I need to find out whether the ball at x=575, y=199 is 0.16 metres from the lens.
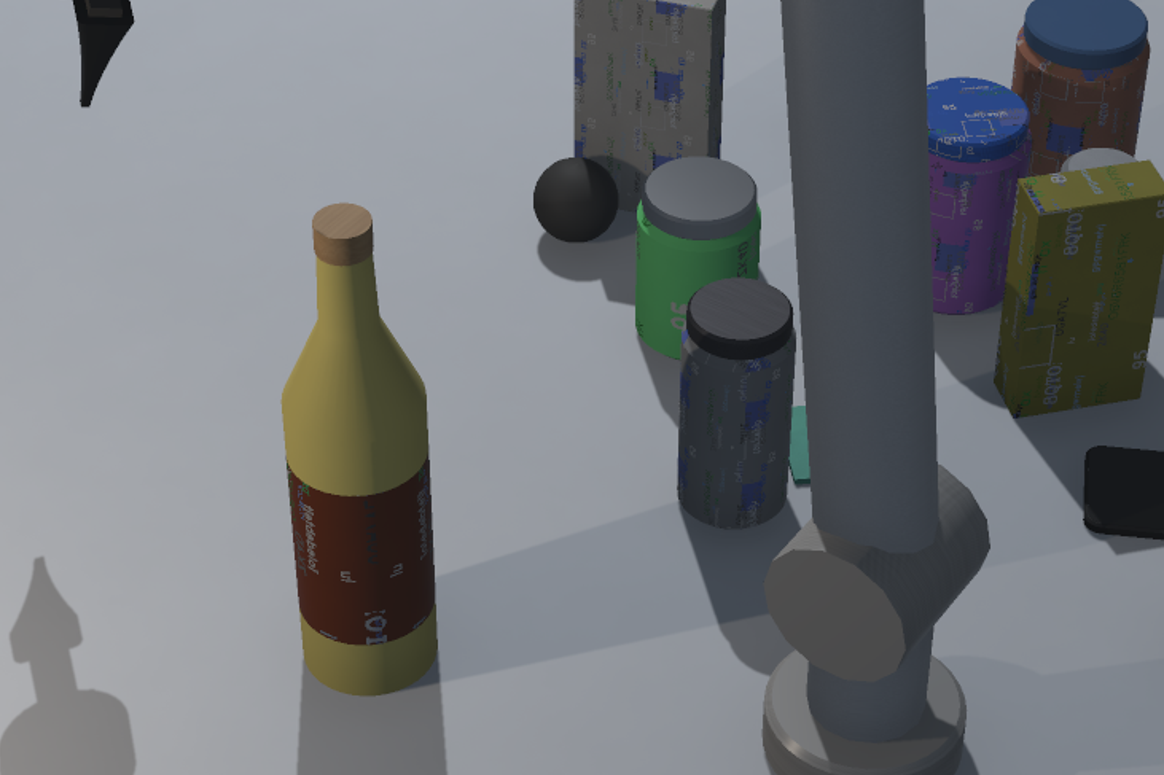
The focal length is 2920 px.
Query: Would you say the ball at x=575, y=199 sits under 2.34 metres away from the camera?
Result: yes
